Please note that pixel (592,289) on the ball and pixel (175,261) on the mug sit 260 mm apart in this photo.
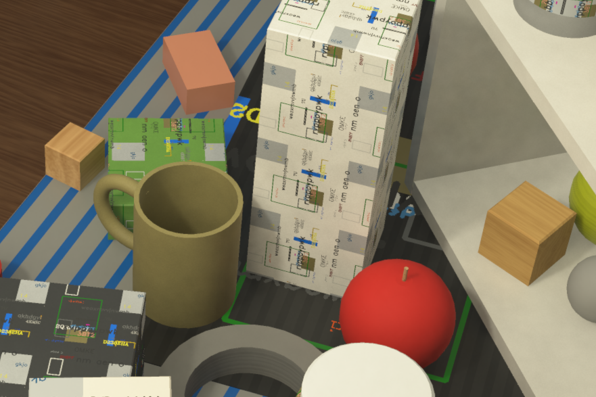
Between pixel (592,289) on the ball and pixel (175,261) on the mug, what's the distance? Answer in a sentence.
The segment joining pixel (592,289) on the ball and pixel (175,261) on the mug has a length of 260 mm.
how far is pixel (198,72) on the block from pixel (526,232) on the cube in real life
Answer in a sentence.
The Euclidean distance from pixel (526,232) on the cube to pixel (198,72) on the block measures 280 mm.
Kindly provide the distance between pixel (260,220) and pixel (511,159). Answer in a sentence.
The straight-line distance between pixel (260,220) and pixel (511,159) is 212 mm.
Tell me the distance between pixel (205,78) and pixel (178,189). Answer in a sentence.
The straight-line distance between pixel (205,78) and pixel (178,189) is 160 mm.
